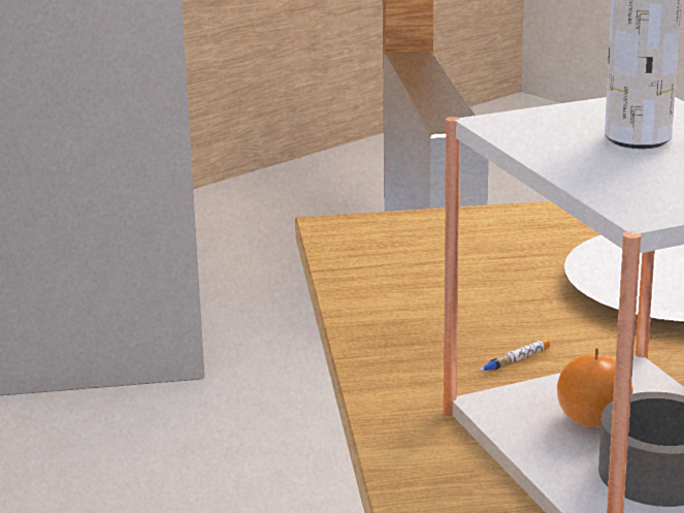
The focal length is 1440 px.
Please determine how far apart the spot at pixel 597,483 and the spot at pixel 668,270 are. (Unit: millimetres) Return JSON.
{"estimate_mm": 462}

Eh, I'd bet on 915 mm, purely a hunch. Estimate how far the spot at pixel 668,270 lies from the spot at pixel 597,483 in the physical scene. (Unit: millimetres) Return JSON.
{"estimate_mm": 462}

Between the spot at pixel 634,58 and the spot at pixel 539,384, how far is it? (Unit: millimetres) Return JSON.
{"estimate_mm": 354}

